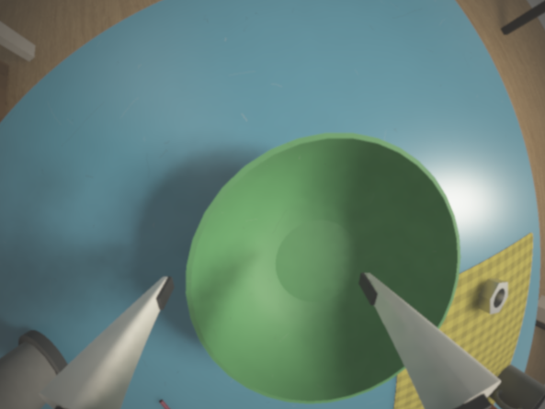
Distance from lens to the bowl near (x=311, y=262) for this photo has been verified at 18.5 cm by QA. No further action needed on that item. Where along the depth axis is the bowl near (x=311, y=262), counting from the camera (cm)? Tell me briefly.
That's 18.5 cm.
